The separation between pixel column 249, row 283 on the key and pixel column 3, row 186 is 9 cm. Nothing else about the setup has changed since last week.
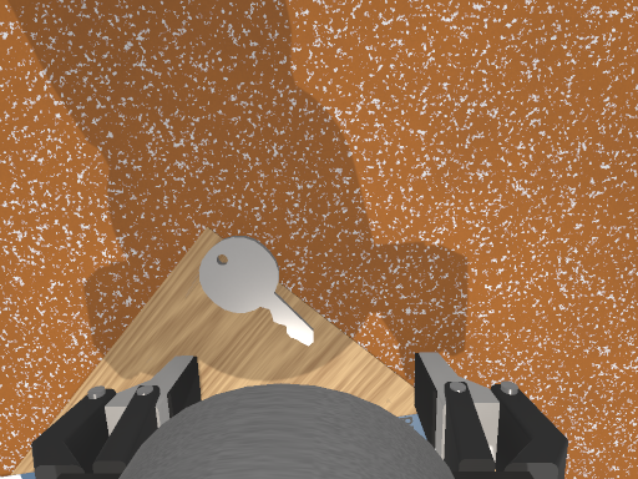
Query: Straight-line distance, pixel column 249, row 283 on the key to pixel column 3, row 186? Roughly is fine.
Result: 9 cm.
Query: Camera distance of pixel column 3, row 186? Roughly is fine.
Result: 12 cm.
